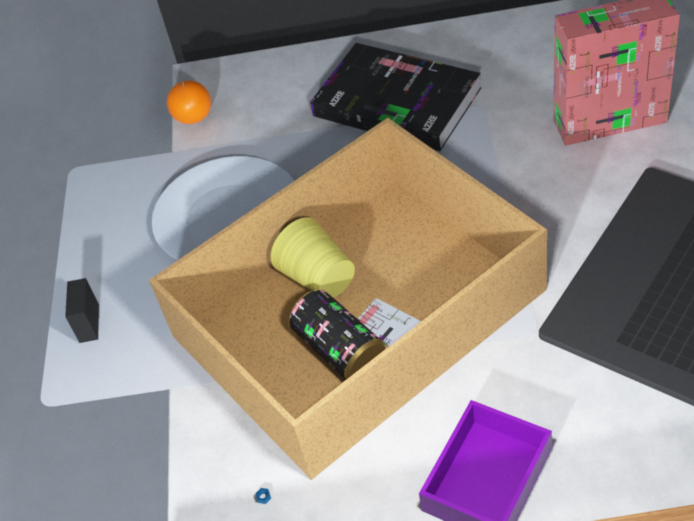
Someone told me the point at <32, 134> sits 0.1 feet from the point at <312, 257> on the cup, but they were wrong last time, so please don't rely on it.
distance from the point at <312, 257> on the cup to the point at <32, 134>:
6.5 feet
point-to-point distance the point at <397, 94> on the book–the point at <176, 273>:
1.6 feet
